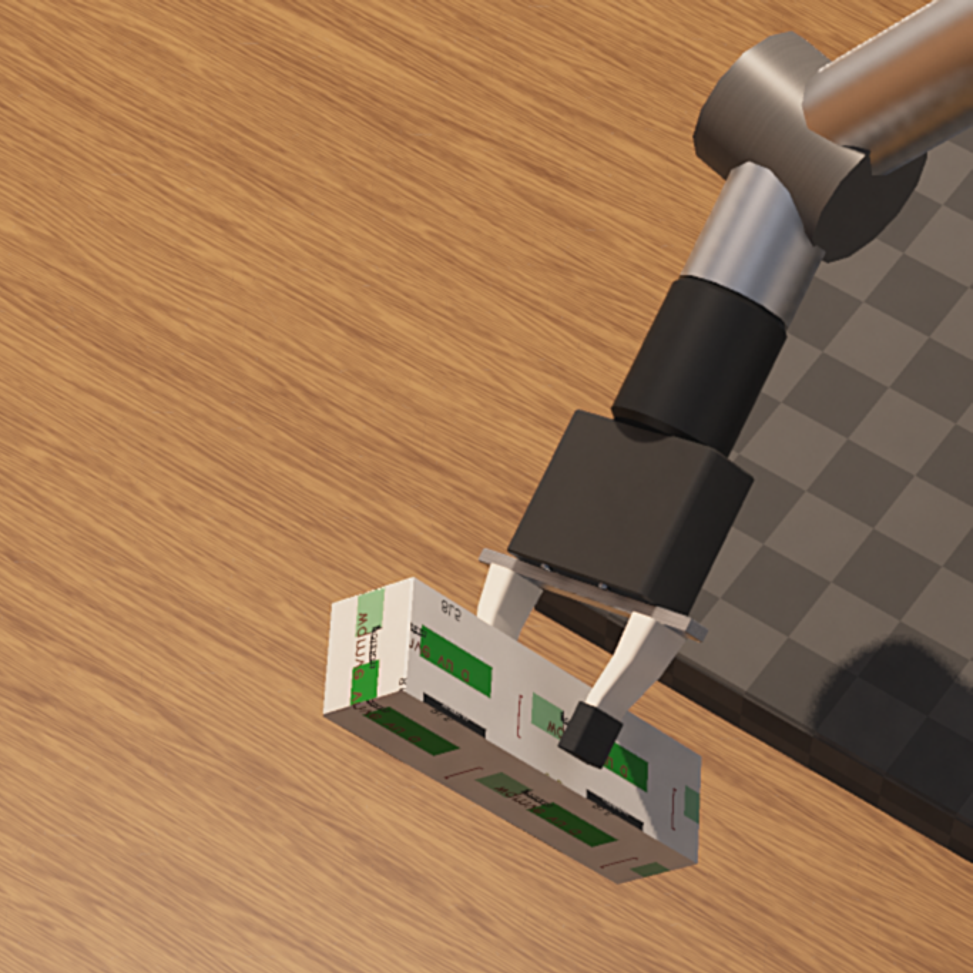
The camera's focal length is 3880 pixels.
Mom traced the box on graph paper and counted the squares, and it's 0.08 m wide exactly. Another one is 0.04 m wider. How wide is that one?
It works out to 0.12 m.

